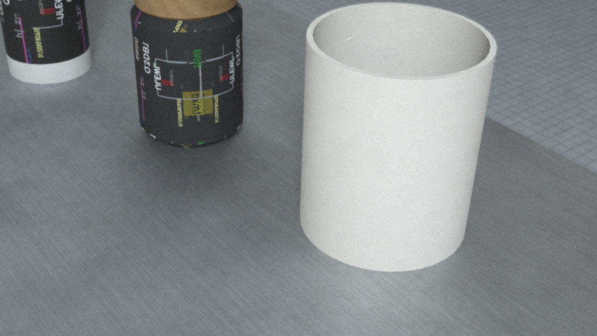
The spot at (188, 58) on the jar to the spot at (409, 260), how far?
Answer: 17 centimetres.
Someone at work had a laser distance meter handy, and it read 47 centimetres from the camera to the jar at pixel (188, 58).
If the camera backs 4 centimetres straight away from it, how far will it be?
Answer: 51 centimetres.
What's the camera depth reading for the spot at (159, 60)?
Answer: 47 centimetres.
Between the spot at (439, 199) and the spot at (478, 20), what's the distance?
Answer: 208 centimetres.
